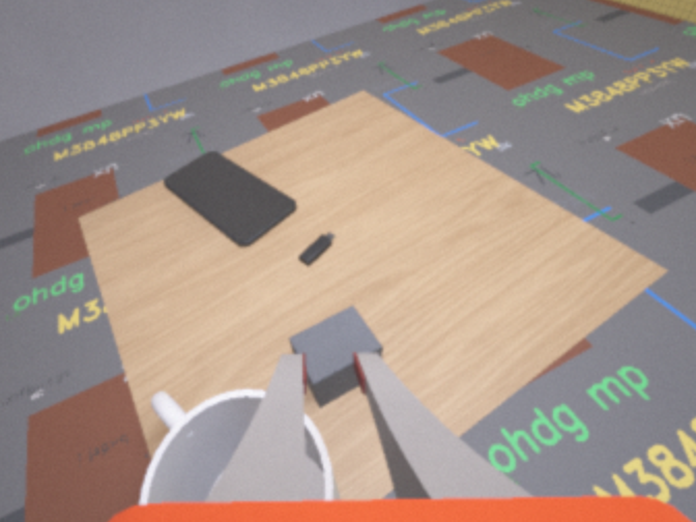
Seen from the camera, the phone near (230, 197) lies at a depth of 386mm.
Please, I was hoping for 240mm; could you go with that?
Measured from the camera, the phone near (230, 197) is 386mm away.
